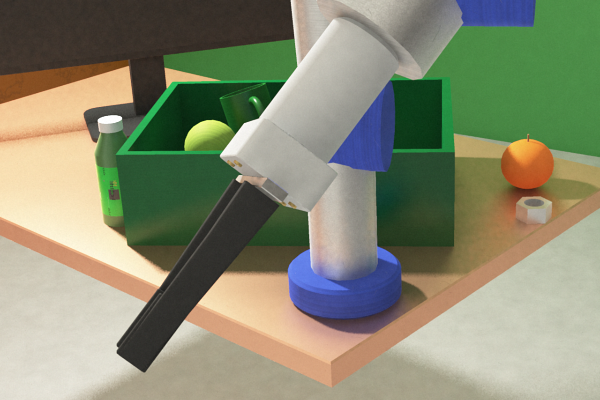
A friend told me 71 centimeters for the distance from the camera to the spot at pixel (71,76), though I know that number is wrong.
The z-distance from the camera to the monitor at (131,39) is 166.7 centimeters.
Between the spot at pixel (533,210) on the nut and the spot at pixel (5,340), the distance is 182 centimeters.
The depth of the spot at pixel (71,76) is 456.5 centimeters.
